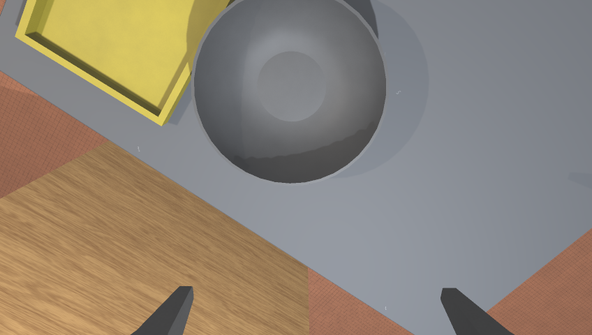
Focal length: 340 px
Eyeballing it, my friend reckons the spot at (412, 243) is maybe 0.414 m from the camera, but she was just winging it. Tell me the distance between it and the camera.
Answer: 0.446 m
